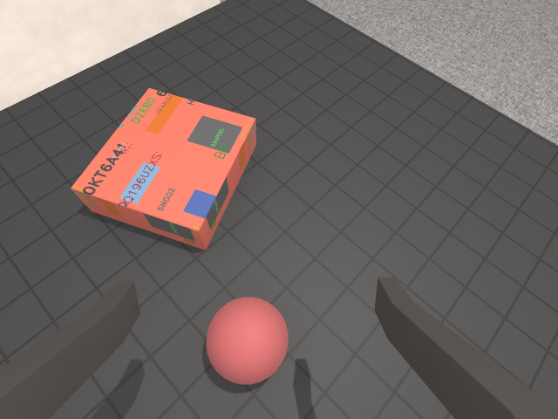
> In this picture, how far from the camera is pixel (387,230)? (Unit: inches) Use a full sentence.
In camera coordinates, pixel (387,230) has a depth of 12.2 inches.
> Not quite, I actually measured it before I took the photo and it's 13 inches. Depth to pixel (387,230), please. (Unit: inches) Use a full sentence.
The distance between the lens and pixel (387,230) is 13 inches.
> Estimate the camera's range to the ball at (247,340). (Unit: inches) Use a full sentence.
The distance between the lens and the ball at (247,340) is 8.5 inches.
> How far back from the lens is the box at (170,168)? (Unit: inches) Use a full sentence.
The box at (170,168) has a depth from the camera of 11.9 inches.
